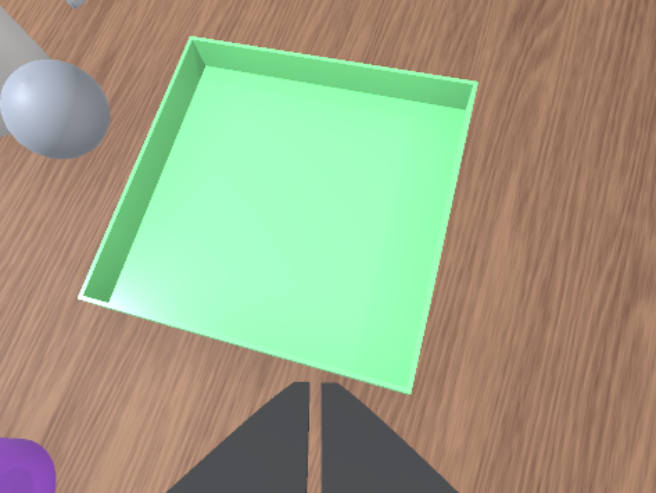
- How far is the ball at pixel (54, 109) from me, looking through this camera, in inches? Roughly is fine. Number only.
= 12
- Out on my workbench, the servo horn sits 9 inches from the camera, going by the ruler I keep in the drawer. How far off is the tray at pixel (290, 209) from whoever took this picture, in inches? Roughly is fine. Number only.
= 13
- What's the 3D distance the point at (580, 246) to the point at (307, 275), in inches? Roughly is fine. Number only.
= 7
